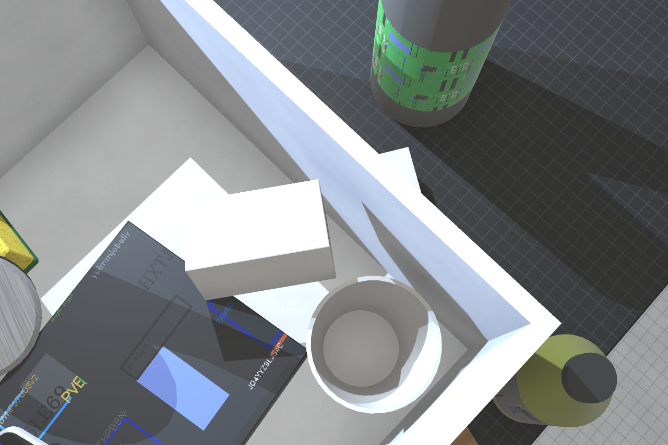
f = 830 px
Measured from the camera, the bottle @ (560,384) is 20.4 inches away.
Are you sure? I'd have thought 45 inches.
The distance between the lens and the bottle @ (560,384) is 20.4 inches.
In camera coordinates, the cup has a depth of 24.8 inches.
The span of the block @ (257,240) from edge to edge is 3.6 inches.
